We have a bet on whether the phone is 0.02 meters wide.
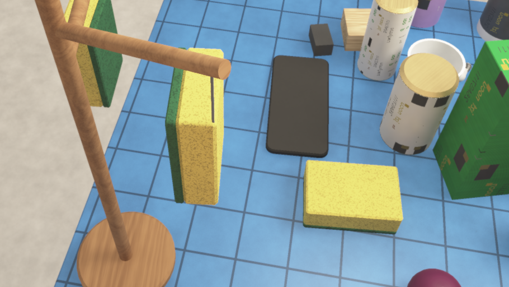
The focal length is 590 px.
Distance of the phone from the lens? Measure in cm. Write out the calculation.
Physical span ≈ 7.8 cm
Edges: (269, 103), (328, 109)
Span in pixels = √((328 − 269)² + (109 − 103)²) = 59 px
Distance = focal length × physical span / span in pixels = 590 × 7.8 / 59 = 78.0 cm
